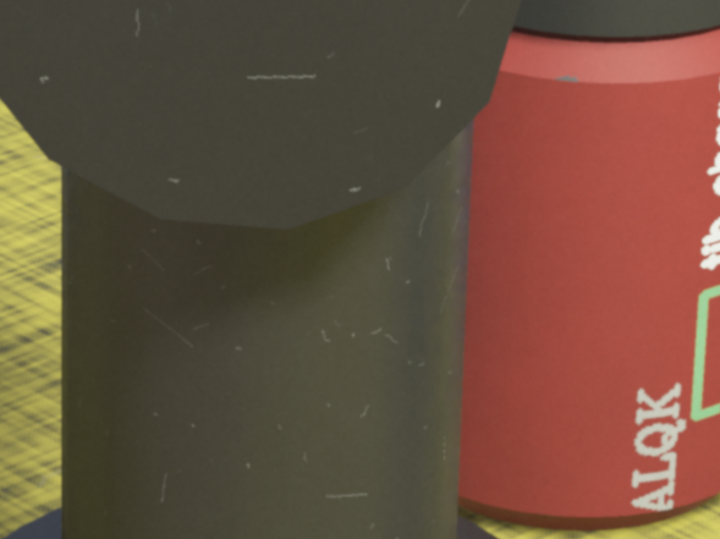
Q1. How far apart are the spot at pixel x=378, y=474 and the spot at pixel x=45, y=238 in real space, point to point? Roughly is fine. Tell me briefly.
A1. About 25 centimetres apart.

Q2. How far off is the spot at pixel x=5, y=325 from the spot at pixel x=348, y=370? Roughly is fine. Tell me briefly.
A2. Roughly 22 centimetres.

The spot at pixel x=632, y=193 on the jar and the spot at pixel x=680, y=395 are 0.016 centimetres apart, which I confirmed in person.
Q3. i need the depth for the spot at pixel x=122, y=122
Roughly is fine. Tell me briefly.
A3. About 58 centimetres.

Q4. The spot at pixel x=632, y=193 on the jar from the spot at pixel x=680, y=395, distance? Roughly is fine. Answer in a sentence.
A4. It looks closer to 4 centimetres, so I'd double-check that 0.016 centimetres.

